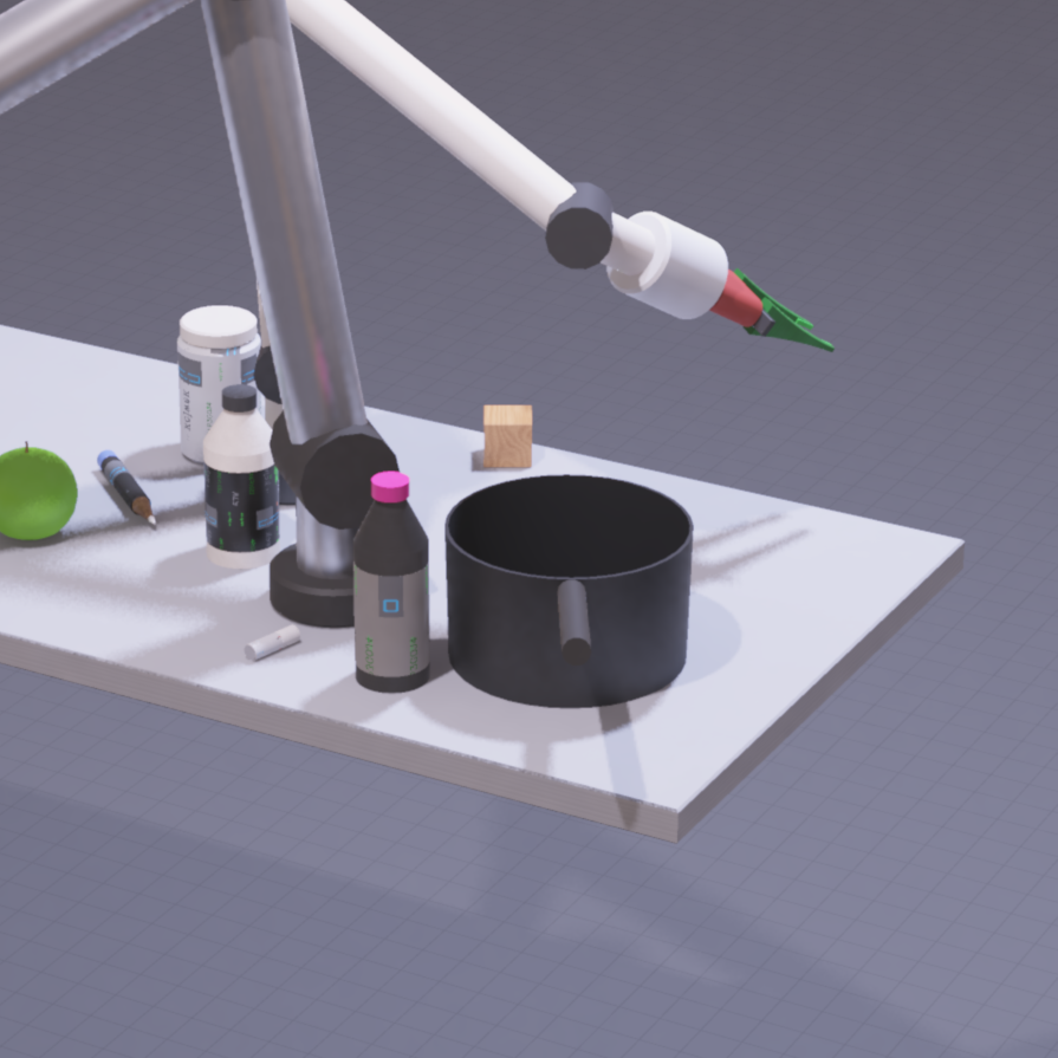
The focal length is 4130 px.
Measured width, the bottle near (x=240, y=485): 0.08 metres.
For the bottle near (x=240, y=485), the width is 0.08 metres.
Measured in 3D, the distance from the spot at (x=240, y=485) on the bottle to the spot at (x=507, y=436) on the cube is 0.4 metres.
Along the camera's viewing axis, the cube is 4.77 metres out.
